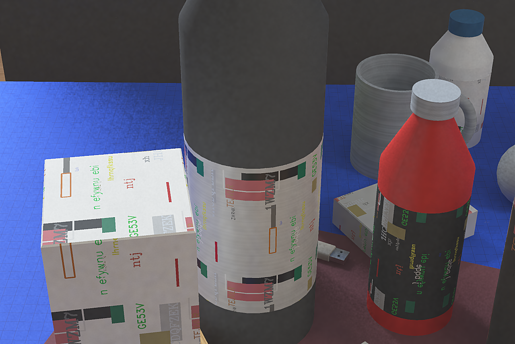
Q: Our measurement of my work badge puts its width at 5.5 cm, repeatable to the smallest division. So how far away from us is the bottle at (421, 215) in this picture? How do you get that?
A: Real size ≈ 6.1 cm
Endpoints: (375, 200), (468, 214)
Size in the image = √((468 − 375)² + (214 − 200)²) = 94 px
Focal length ≈ 930 px
Distance = focal length × real size ÷ size in the image = 930 × 6.1 ÷ 94 = 60.4 cm
